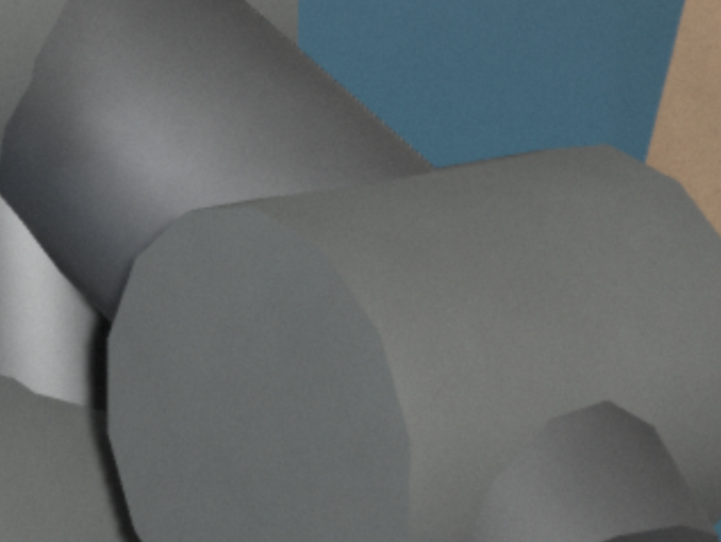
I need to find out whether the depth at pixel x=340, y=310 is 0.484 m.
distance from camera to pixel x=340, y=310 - 0.617 m.
